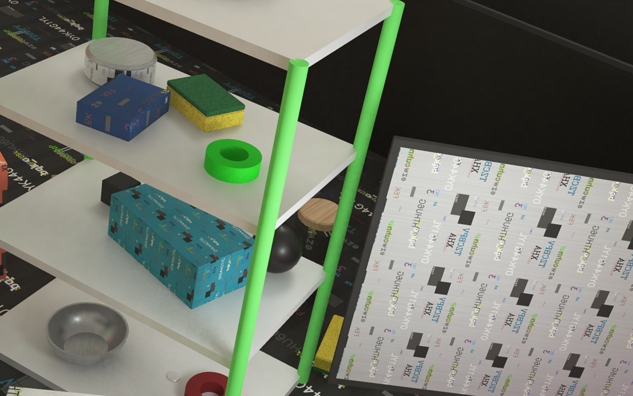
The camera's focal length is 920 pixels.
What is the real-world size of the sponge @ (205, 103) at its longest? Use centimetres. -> 9.3
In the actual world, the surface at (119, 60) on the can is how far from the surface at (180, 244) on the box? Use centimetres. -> 22.9
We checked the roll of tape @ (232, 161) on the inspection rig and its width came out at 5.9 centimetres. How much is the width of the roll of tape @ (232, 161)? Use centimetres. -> 5.9
